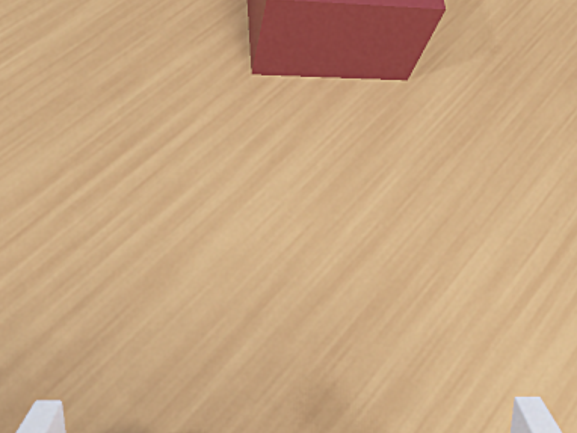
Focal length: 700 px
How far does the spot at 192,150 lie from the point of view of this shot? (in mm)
The spot at 192,150 sits 306 mm from the camera.

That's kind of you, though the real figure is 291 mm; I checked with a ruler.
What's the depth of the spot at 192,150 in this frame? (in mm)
Along the camera's viewing axis, the spot at 192,150 is 291 mm out.

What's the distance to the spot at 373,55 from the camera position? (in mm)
Along the camera's viewing axis, the spot at 373,55 is 304 mm out.

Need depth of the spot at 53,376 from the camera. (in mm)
The camera sees the spot at 53,376 at a depth of 247 mm.

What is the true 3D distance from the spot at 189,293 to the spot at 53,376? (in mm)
The distance from the spot at 189,293 to the spot at 53,376 is 54 mm.

